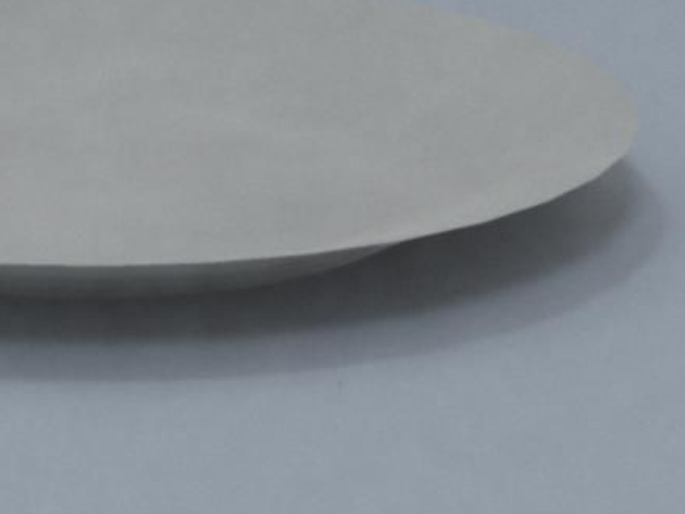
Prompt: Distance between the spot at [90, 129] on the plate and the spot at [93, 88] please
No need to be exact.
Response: 3 cm

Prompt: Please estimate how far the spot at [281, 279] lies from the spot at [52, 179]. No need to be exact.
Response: 8 cm

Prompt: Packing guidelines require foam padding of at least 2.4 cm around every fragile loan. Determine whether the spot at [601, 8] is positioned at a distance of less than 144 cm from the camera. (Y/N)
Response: Y

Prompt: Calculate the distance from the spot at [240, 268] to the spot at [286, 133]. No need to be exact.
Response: 13 cm

